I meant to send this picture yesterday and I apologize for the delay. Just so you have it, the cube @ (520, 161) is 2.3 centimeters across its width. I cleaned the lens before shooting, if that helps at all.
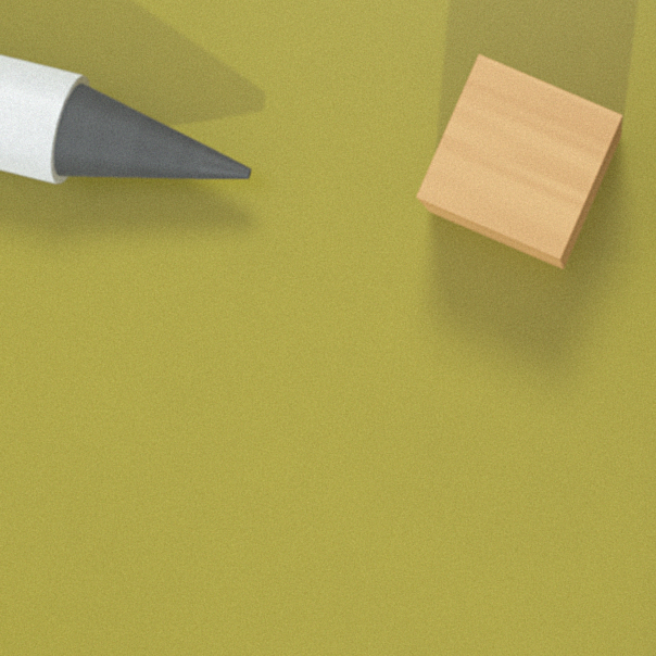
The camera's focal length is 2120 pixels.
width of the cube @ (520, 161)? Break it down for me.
True size: about 2.3 cm, as given
No estimate is needed, so the answer is 2.3 cm.
